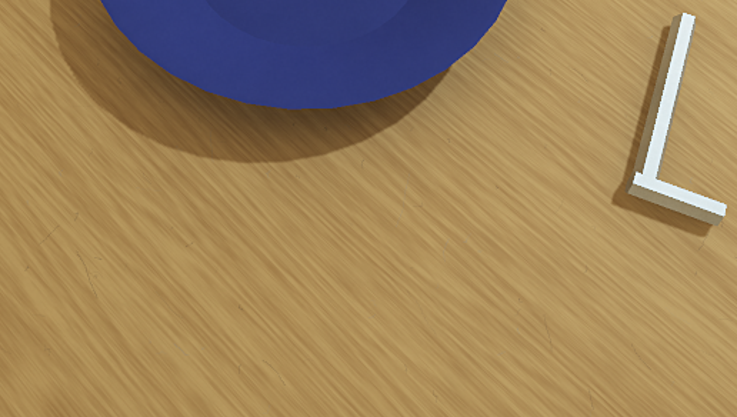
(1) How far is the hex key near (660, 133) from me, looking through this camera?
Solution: Estimated at 26.8 centimetres.
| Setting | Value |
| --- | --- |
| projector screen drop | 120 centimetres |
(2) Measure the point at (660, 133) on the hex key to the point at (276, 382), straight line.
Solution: Straight line: 16.4 centimetres.
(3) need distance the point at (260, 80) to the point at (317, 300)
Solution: About 8.1 centimetres apart.
